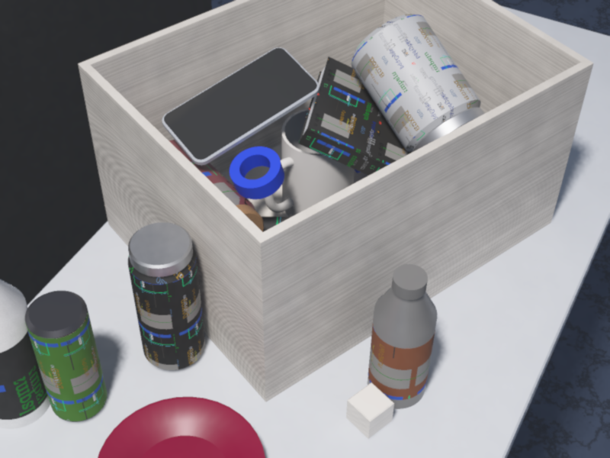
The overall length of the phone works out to 16 cm.
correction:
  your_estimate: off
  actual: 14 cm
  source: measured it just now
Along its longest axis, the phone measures 14 cm.
